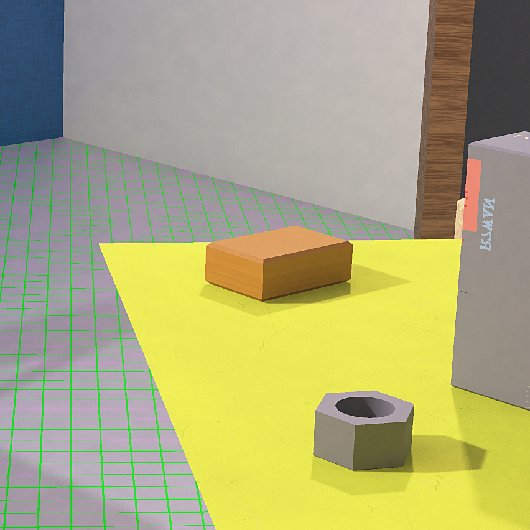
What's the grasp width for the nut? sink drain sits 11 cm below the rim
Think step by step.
Distance ≈ 48.1 cm
Opposite edges: (314, 427), (411, 433)
Span in the image = √((411 - 314)² + (433 - 427)²) = 97 px
Focal length ≈ 1720 px
Physical span = distance · span in the image / focal length = 48.1 · 97 / 1720 = 2.7 cm
